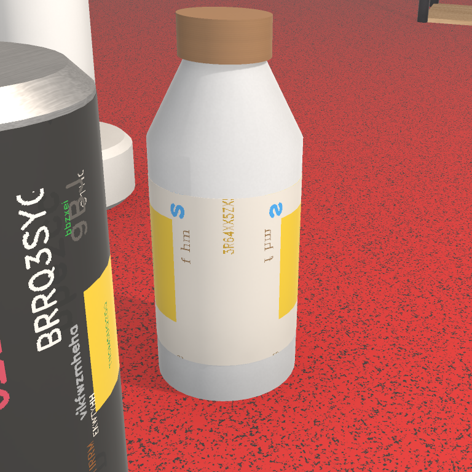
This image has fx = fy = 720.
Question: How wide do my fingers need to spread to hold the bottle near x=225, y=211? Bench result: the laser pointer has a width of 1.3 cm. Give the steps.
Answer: Distance from the camera ≈ 23.9 cm
Edges: (149, 204), (300, 204)
Size in the image = 300 − 149 = 151 px
True size = distance from the camera × size in the image / focal length = 23.9 × 151 / 720 = 5.0 cm
